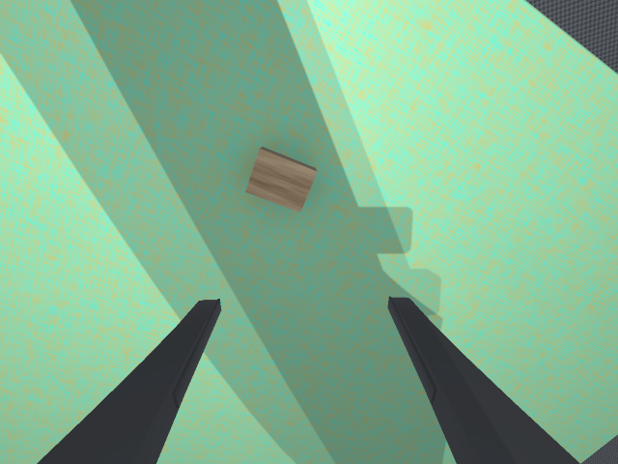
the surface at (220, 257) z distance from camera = 24 cm
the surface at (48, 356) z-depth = 27 cm
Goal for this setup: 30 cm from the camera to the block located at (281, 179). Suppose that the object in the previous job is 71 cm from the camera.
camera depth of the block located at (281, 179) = 20 cm
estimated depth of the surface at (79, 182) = 21 cm
